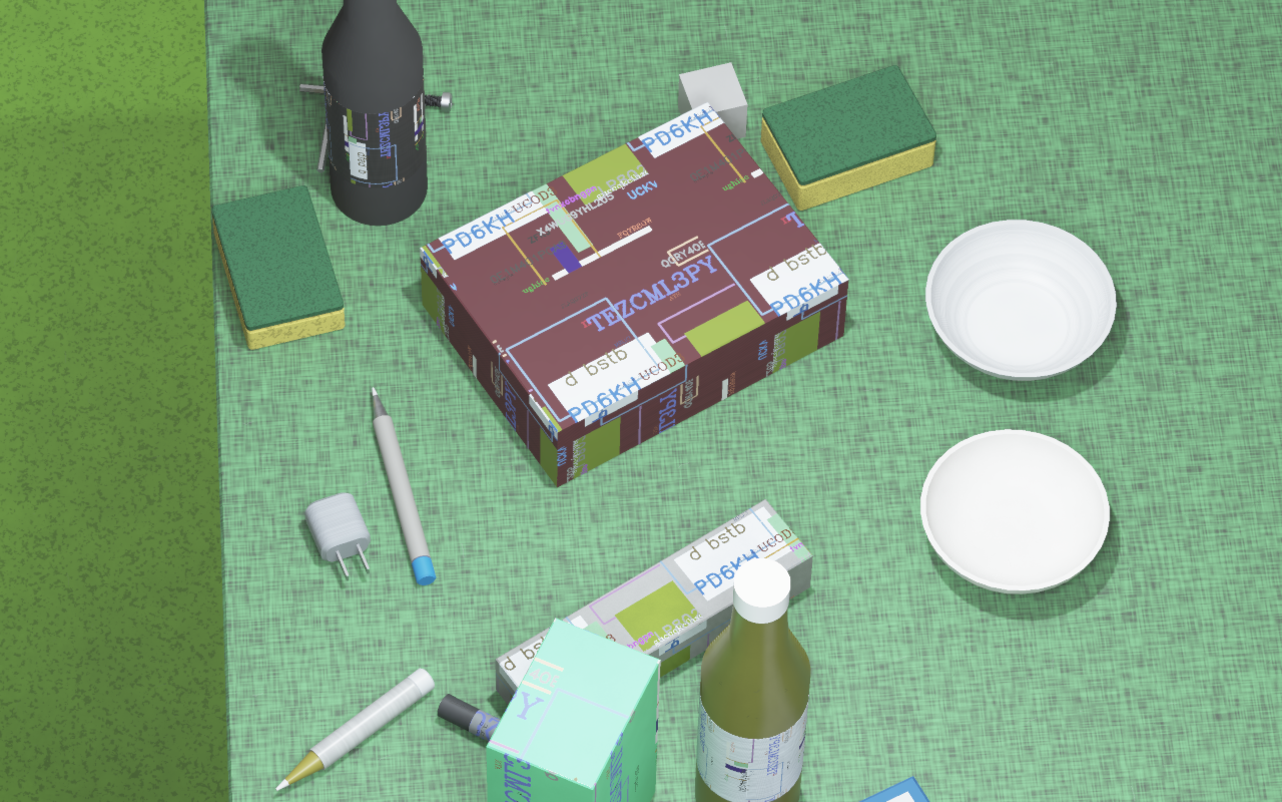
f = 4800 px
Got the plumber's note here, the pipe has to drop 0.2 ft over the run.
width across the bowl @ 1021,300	0.4 ft
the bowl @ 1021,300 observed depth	9.6 ft
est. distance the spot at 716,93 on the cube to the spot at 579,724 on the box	1.7 ft
